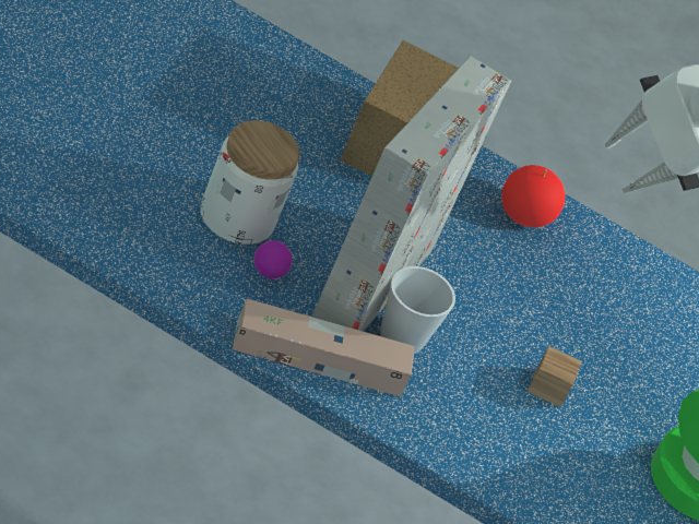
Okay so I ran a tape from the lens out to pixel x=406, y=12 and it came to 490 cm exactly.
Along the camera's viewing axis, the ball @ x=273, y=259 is 314 cm out.
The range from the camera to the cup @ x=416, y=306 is 317 cm.
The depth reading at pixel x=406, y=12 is 490 cm.
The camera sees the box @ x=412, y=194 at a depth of 296 cm.
